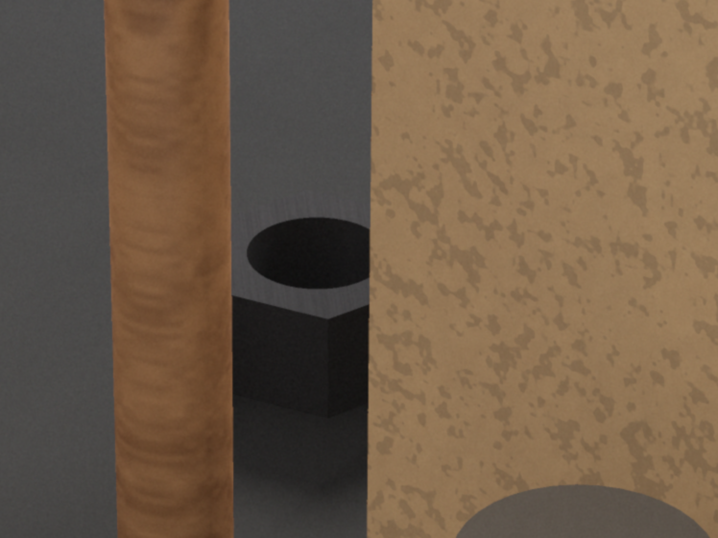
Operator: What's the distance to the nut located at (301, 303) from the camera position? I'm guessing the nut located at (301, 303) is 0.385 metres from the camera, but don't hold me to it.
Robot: The camera is 0.725 metres from the nut located at (301, 303).
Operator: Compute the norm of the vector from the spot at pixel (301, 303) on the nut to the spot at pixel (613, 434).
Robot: About 0.208 metres, straight-line.
